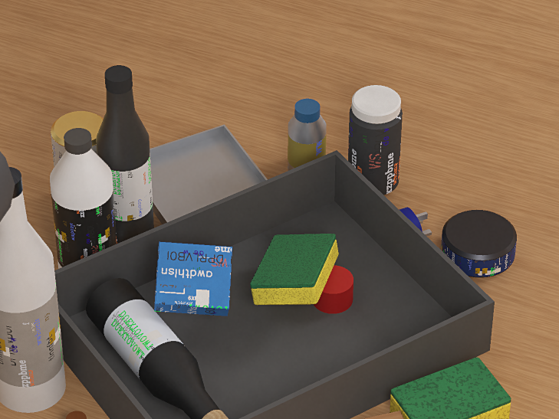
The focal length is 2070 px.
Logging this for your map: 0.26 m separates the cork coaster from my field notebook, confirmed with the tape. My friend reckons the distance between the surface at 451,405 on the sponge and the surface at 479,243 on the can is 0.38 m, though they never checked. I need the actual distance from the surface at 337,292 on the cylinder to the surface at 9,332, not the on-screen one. About 0.38 m.
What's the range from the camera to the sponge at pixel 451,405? About 2.16 m.
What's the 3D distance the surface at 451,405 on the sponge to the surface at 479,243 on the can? About 0.26 m.
